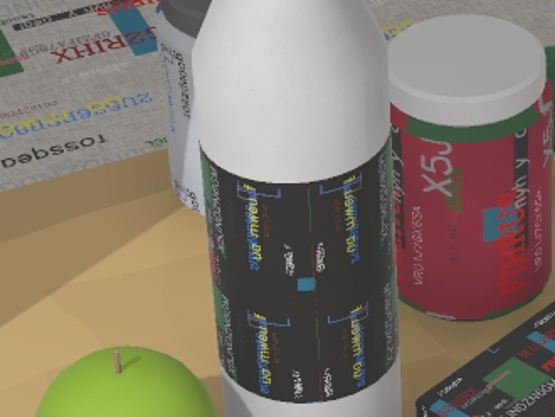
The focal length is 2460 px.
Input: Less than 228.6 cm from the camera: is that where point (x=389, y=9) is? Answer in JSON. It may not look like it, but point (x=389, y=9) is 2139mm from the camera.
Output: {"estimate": true}
